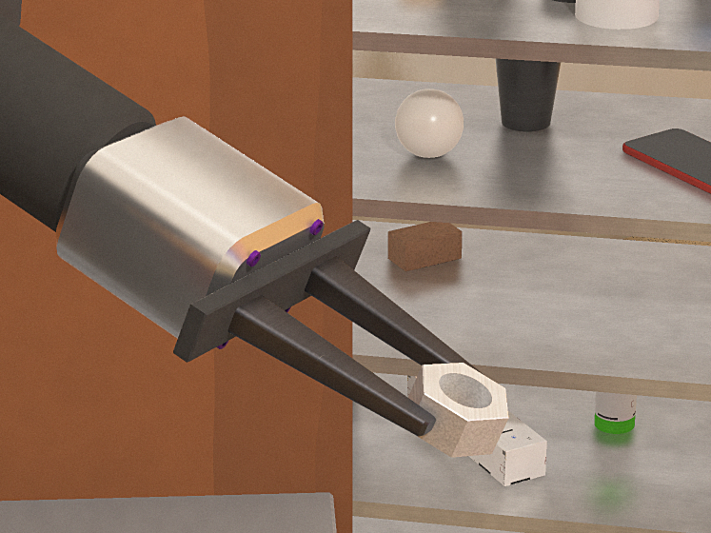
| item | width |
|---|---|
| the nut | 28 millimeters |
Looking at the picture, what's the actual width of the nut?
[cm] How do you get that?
Real span = 2.8 cm (given)
Answer: 2.8 cm
